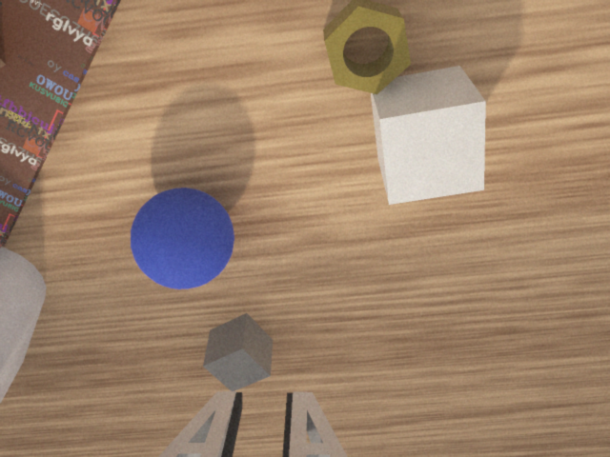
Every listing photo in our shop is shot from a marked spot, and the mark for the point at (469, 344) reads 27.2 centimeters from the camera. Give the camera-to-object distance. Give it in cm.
27.2 centimeters

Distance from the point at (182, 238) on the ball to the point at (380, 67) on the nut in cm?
9.1 centimeters

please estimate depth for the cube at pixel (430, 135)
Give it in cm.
16.7 centimeters

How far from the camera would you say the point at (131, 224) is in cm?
22.7 centimeters

